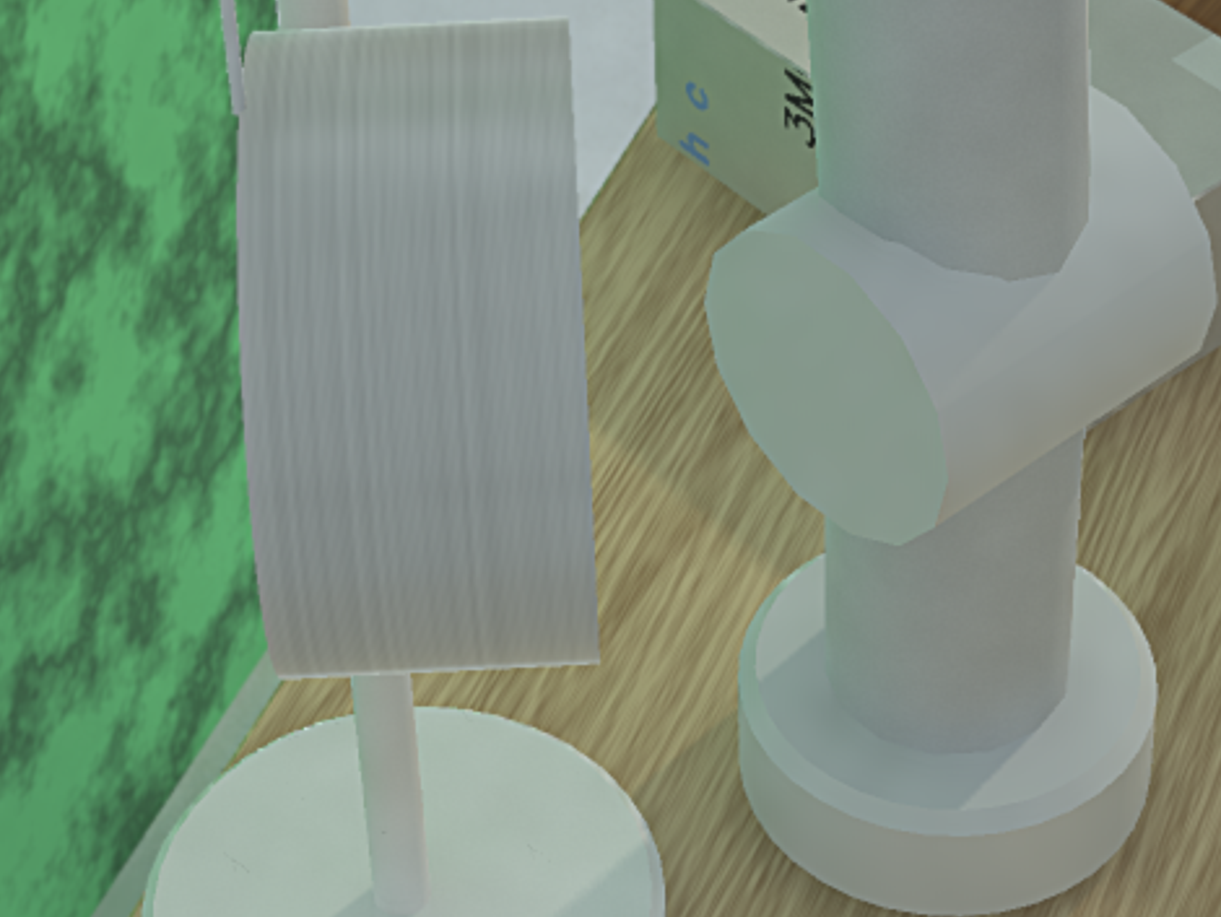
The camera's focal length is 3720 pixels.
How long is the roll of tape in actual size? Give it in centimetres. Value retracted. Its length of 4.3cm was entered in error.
9.5cm
